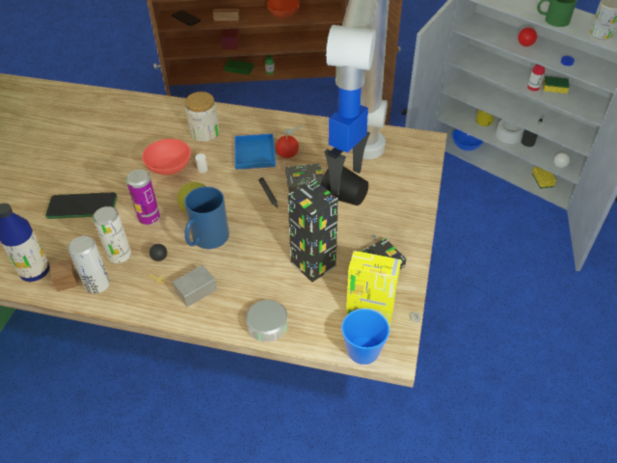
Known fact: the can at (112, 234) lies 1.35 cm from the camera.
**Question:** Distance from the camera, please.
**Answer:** 1.35 cm can't be right. It looks like about 1.35 meters.

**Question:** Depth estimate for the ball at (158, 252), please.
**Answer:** 1.39 meters

